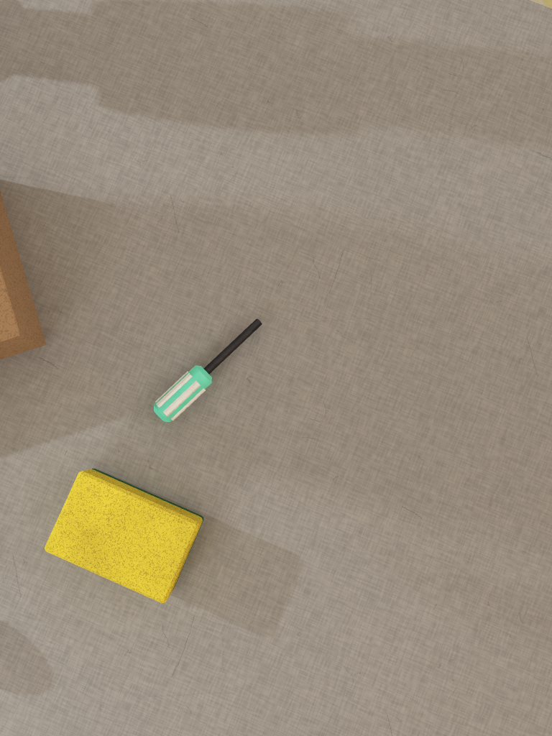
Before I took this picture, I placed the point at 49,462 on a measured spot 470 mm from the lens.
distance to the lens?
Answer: The camera is 470 mm from the point at 49,462.
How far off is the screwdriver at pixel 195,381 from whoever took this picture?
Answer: The camera is 457 mm from the screwdriver at pixel 195,381.
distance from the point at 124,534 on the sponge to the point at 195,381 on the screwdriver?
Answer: It comes to 118 mm.
